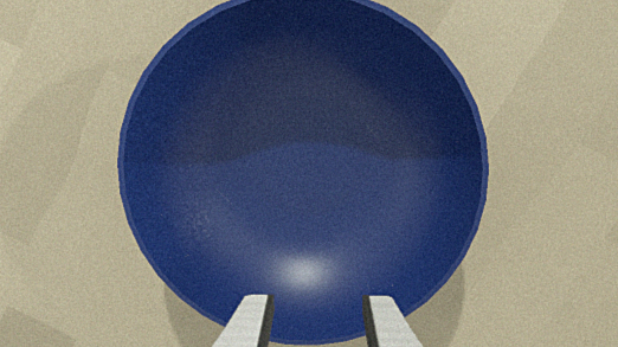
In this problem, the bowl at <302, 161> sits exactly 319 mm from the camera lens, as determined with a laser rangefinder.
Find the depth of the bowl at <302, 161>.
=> The depth is 319 mm.
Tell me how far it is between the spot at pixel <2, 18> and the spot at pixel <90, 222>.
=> It comes to 141 mm.
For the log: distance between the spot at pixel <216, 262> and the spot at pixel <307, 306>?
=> 63 mm
